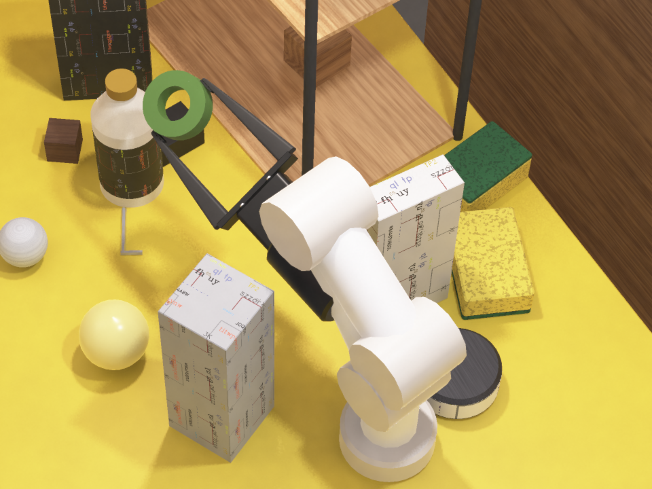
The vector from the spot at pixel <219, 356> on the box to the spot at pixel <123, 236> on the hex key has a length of 1.1 ft.
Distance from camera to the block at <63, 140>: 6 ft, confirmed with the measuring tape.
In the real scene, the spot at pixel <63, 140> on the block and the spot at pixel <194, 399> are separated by 1.2 ft, point to point.
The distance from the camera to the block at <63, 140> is 6 ft.
